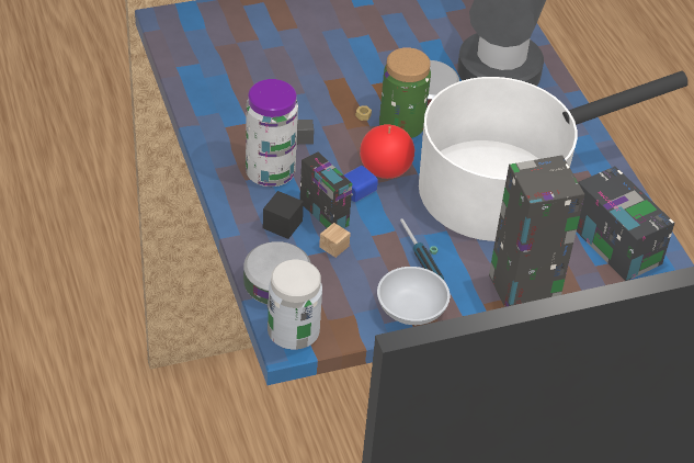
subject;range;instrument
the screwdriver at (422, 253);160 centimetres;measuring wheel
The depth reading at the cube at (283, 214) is 160 centimetres.
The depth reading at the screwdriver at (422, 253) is 160 centimetres.
